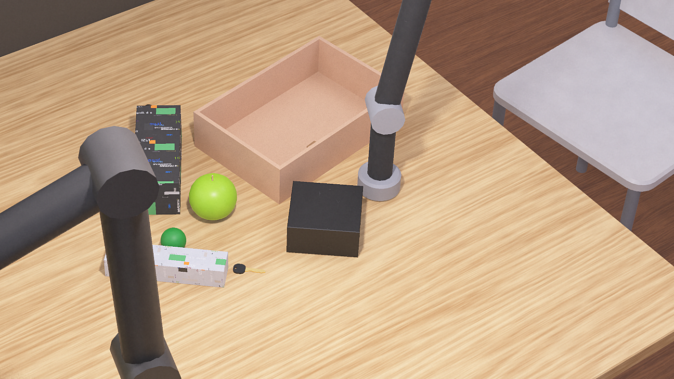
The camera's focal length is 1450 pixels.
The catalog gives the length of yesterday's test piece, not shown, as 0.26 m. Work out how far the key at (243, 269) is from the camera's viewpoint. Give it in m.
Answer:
About 2.2 m.
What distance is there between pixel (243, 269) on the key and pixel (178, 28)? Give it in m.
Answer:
My estimate is 0.6 m.
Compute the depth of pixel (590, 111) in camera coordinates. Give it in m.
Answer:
Its depth is about 3.2 m.
